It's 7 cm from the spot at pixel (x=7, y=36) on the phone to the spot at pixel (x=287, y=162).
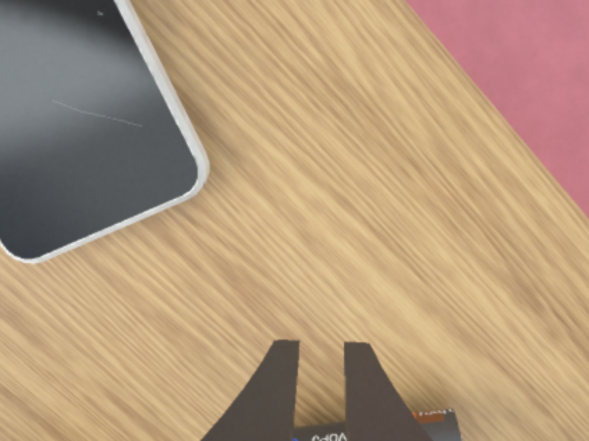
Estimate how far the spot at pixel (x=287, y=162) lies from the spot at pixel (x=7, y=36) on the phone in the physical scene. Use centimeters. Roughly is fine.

7

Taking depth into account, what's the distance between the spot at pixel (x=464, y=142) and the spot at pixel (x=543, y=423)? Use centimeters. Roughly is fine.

8

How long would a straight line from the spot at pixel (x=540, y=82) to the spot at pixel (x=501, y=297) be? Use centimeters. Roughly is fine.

53

